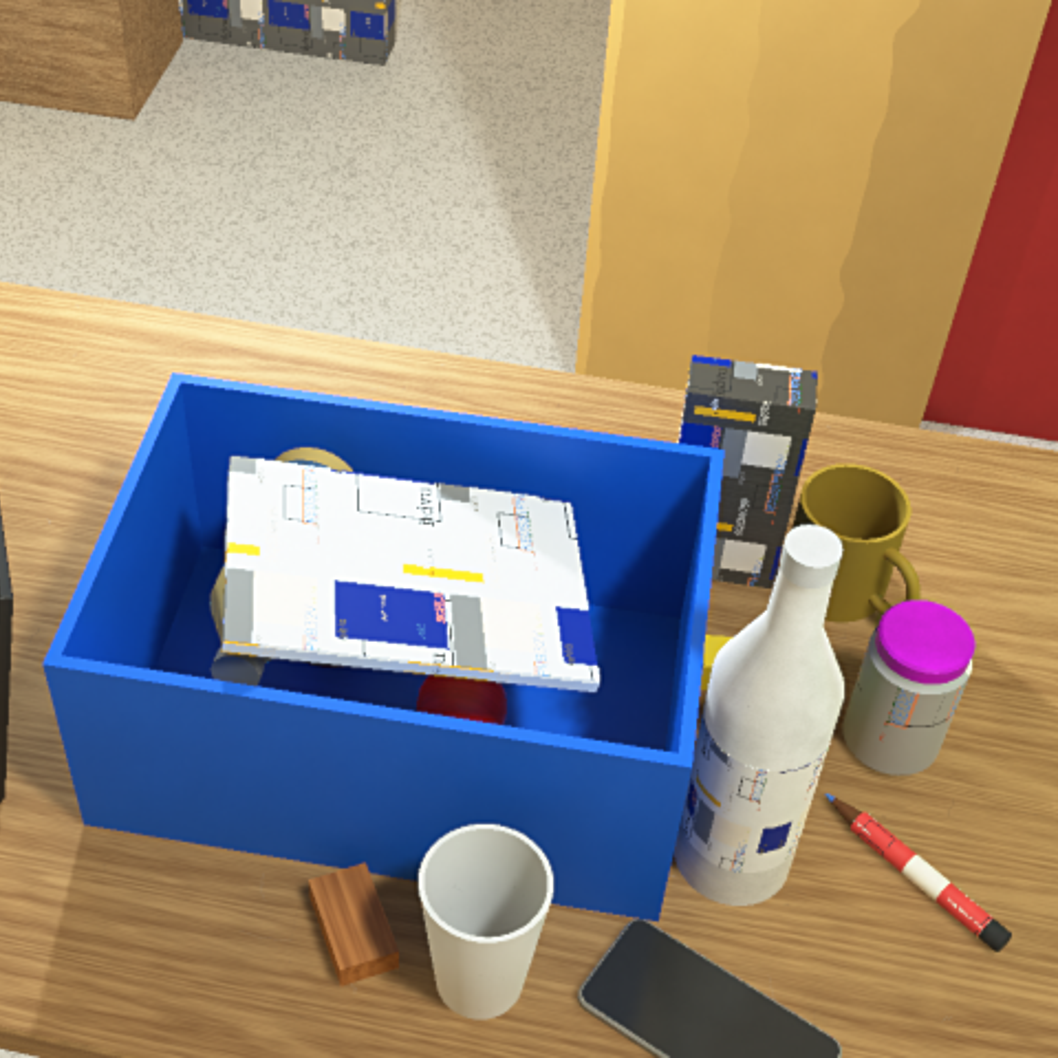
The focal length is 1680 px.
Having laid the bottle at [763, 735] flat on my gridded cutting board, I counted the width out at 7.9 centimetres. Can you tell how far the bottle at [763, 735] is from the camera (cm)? 101.8 centimetres from the camera.
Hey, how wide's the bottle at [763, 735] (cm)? 7.9 centimetres wide.
